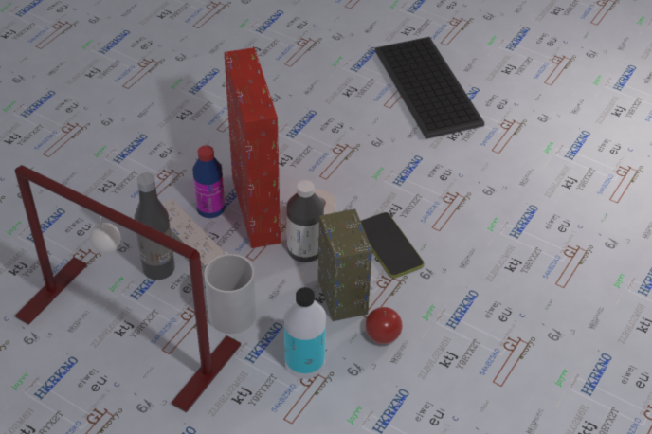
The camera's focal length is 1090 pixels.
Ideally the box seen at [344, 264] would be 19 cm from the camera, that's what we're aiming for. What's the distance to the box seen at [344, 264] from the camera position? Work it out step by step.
Actual size ≈ 19.6 cm
Opposite edges: (345, 210), (345, 318)
Size in the image = 318 − 210 = 108 px
Distance from the camera = focal length × actual size ÷ size in the image = 1090 × 19.6 ÷ 108 = 197.8 cm
